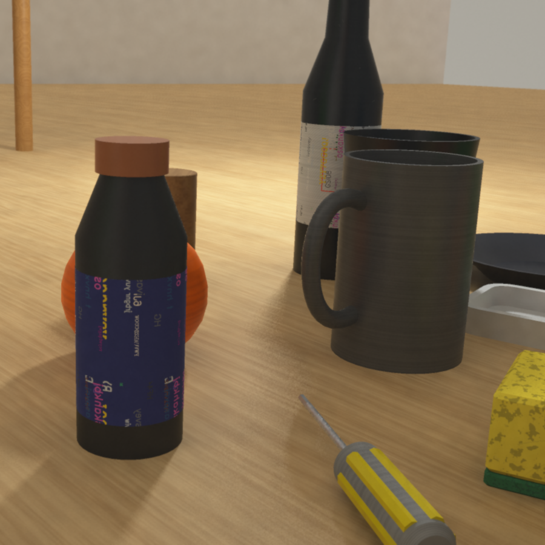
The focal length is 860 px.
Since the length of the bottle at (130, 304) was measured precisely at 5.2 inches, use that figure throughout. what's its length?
5.2 inches
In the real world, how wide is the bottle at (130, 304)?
1.8 inches
